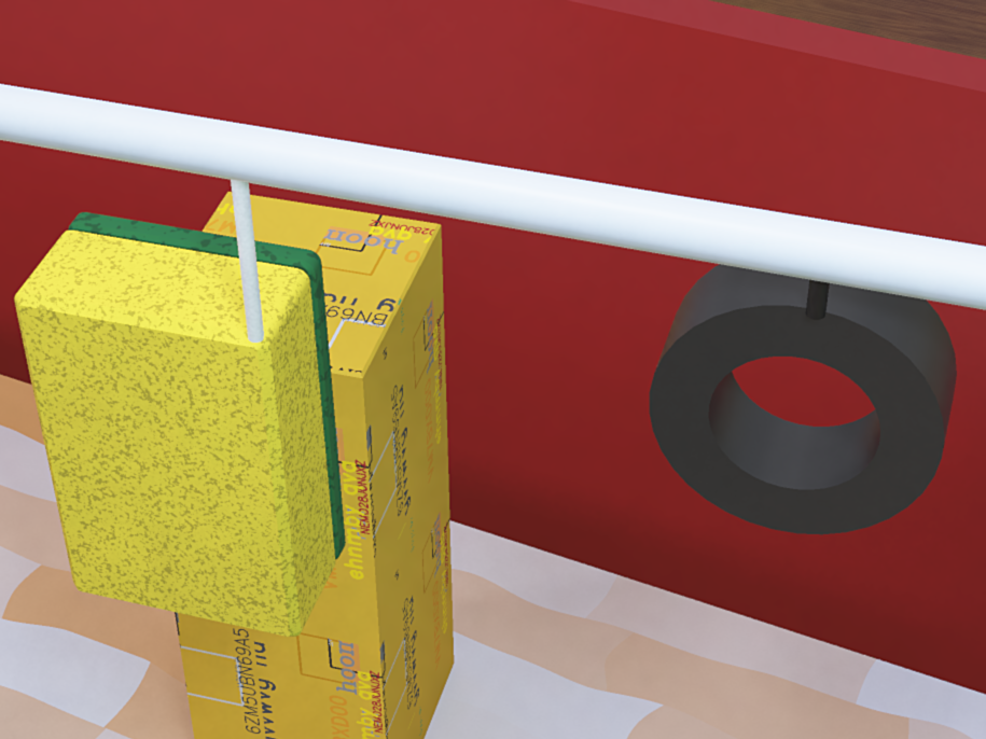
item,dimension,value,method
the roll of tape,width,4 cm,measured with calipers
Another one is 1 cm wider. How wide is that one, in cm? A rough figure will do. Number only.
5
